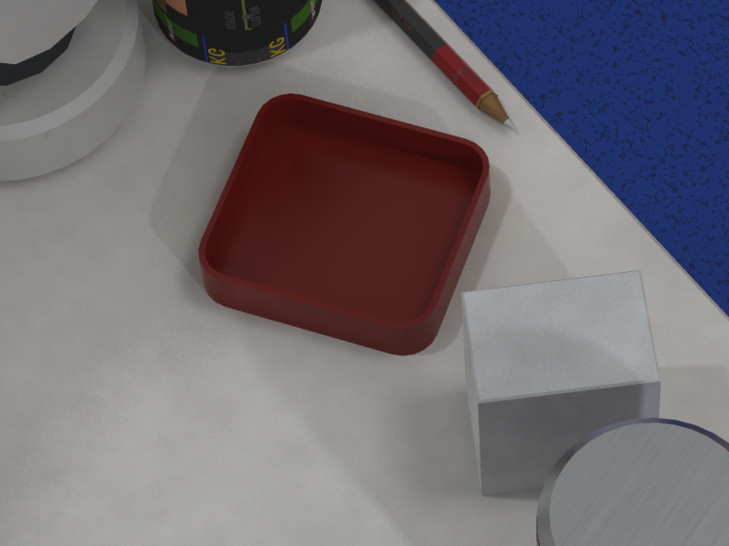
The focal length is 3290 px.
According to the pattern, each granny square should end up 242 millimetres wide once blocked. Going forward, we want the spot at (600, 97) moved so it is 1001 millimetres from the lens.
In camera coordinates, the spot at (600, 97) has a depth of 2025 millimetres.
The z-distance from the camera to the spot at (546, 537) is 1037 millimetres.
